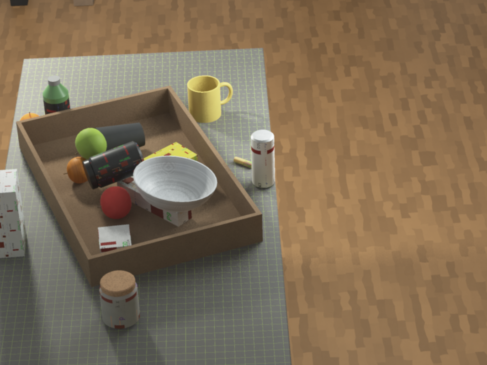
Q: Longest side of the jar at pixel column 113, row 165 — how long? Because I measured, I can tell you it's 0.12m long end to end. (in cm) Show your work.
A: Actual size = 12.0 cm (given)
There's nothing to calculate: the length is 12.0 cm.
